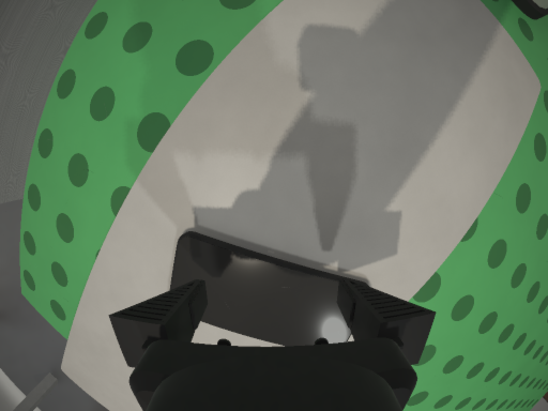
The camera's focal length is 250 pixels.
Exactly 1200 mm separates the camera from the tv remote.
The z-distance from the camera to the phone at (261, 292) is 161 mm.
